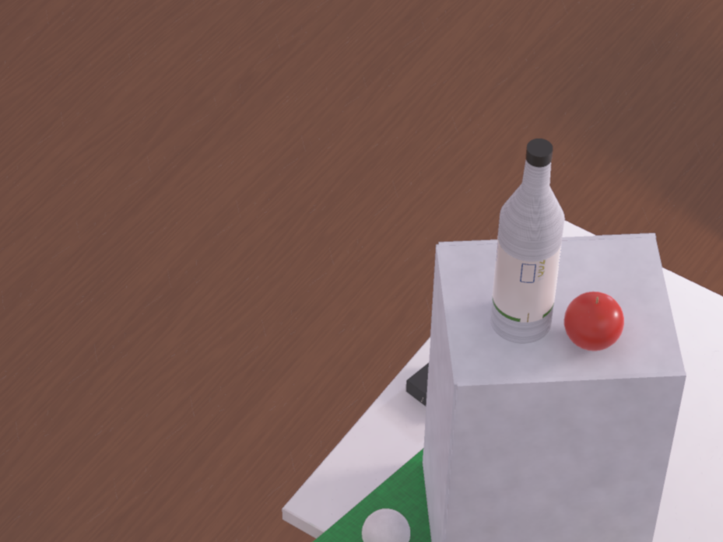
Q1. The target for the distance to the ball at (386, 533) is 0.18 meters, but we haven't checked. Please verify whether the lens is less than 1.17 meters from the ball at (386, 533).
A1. No

